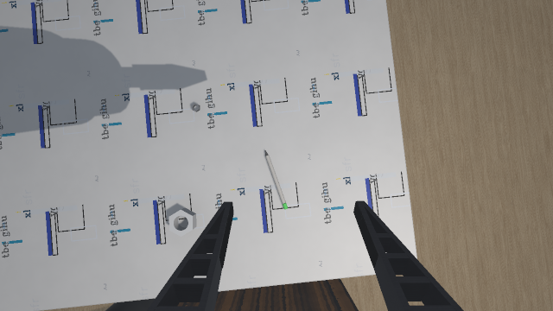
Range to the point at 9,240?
Depth: 17.3 inches.
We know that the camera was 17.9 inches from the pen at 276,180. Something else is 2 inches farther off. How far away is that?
That comes to 19.9 inches.
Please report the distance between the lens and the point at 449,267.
48.5 inches from the camera.
